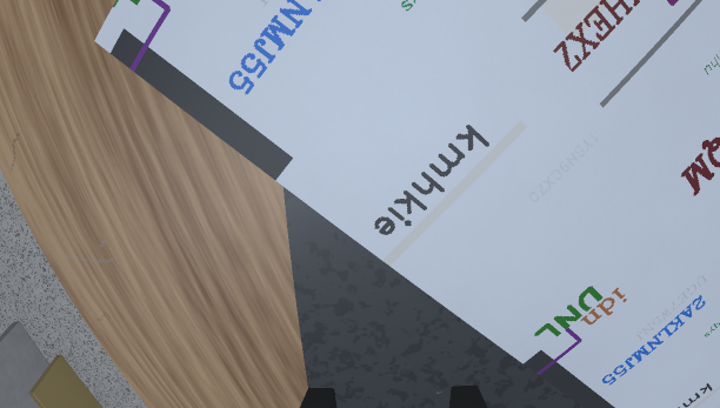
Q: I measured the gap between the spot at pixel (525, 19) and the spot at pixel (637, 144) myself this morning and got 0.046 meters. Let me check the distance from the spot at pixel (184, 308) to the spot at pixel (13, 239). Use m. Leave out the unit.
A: 1.922
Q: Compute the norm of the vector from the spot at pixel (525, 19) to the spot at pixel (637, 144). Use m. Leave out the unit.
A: 0.046
